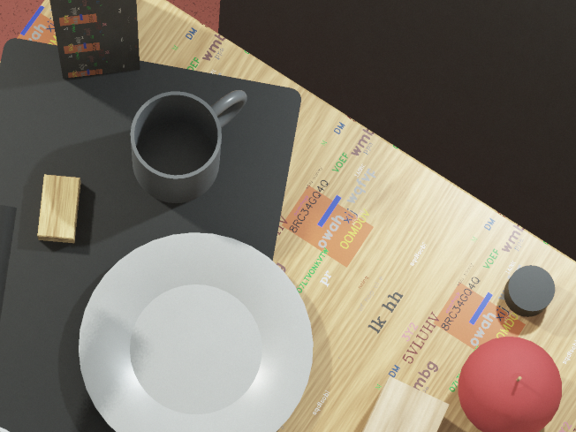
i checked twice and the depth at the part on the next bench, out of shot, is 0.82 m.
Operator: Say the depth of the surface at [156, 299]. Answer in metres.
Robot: Approximately 1.67 m
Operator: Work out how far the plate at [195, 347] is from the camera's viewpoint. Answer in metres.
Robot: Approximately 1.66 m
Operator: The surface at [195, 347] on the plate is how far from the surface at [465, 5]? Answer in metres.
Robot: Approximately 0.59 m
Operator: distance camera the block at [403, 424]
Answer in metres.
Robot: Approximately 1.6 m
